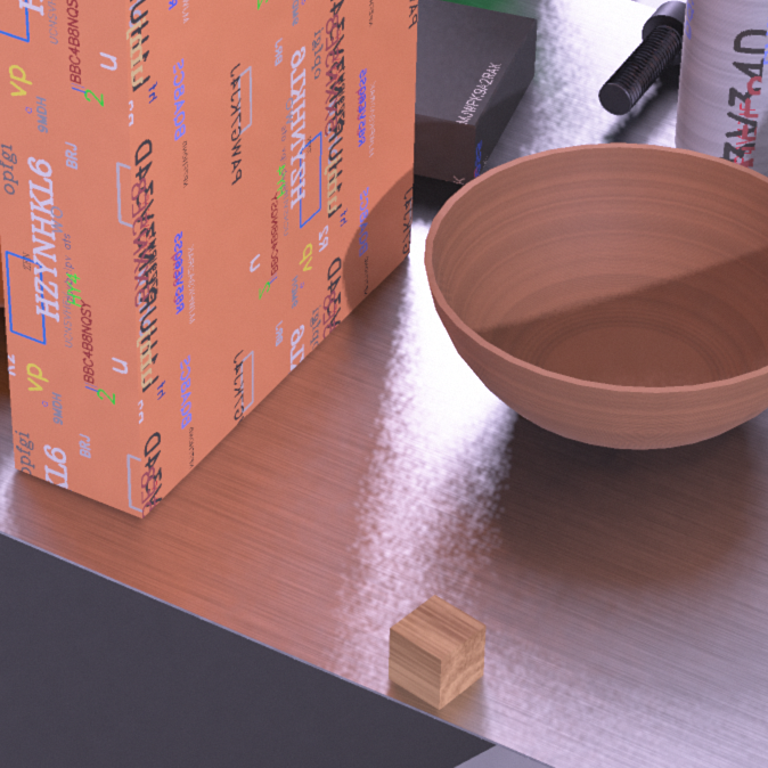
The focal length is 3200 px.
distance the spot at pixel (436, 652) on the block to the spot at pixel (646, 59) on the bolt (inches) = 15.2
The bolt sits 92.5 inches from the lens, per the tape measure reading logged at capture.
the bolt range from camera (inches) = 92.5
